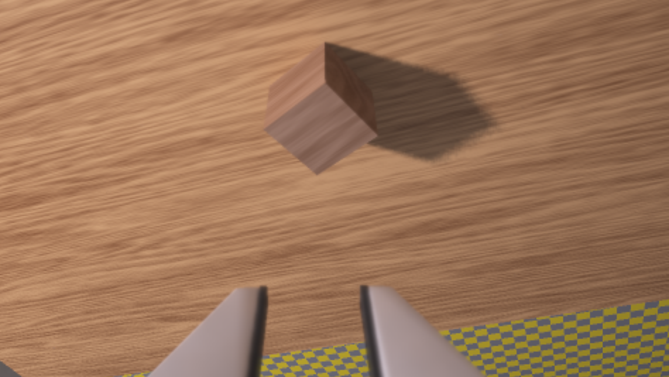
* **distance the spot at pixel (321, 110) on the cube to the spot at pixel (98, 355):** 30 cm.
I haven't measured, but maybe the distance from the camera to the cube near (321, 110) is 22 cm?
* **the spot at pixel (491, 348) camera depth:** 39 cm.
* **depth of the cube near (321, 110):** 20 cm.
